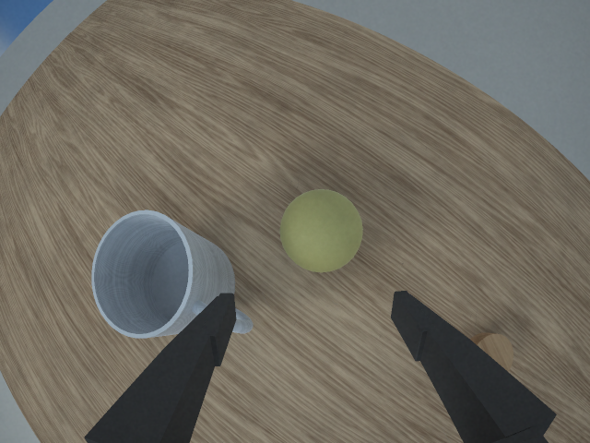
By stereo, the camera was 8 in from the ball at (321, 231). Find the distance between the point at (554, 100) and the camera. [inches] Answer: The camera is 38 in from the point at (554, 100).
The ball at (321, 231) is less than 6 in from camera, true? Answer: No
